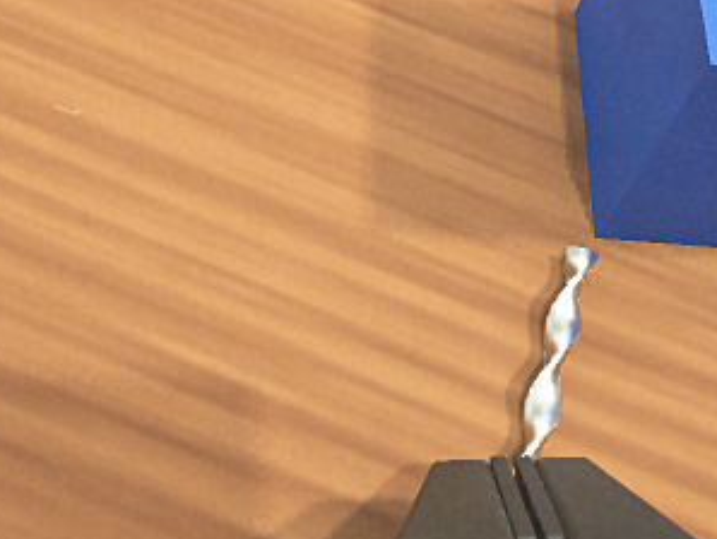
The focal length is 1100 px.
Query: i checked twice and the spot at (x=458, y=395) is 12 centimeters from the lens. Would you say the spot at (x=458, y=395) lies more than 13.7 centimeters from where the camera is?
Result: nope
